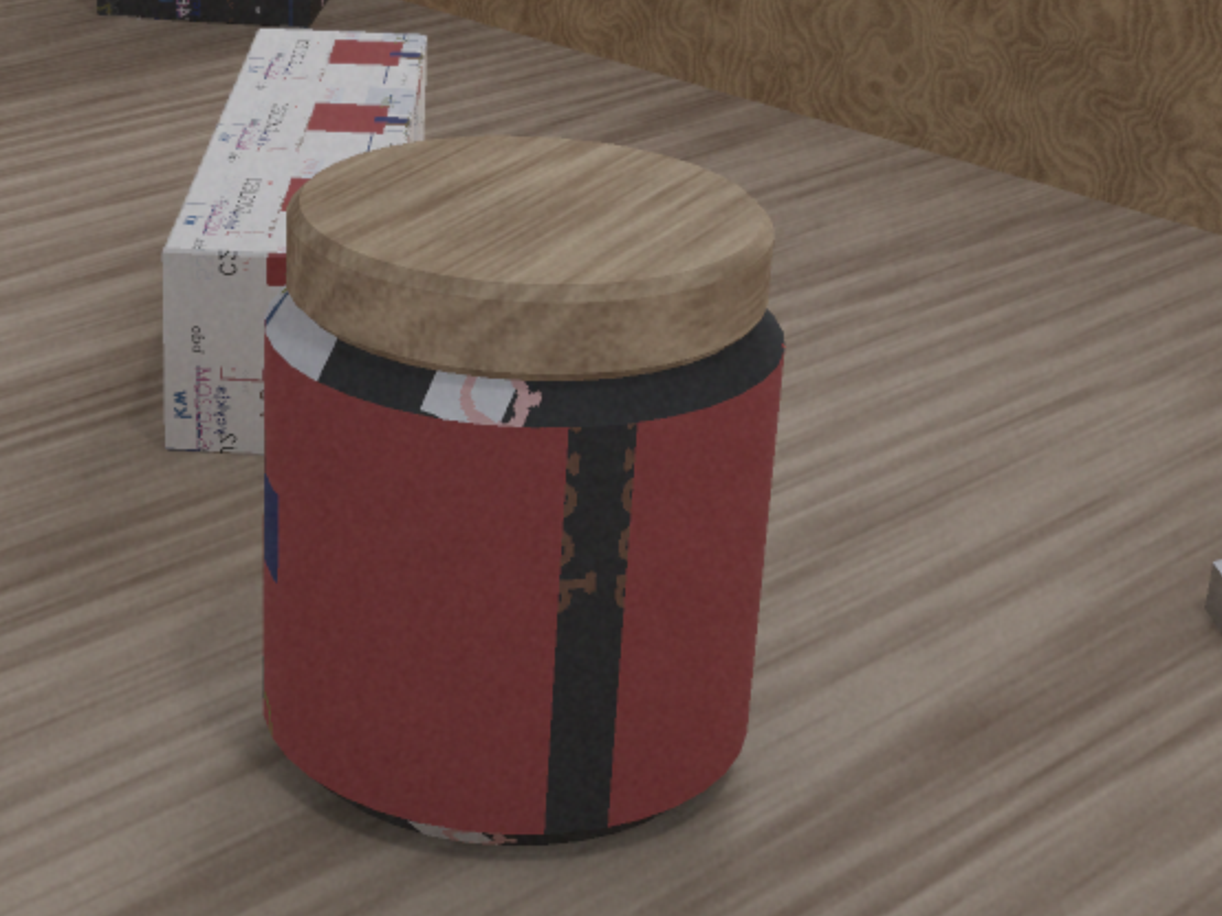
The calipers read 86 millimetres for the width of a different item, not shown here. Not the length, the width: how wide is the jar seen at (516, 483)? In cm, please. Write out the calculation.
Depth ≈ 39.5 cm
Edge pixels: (266, 489), (770, 492)
Size in the image = √((770 − 266)² + (492 − 489)²) = 504 px
Focal length ≈ 2530 px
Real size = depth × size in the image ÷ focal length = 39.5 × 504 ÷ 2530 = 7.9 cm
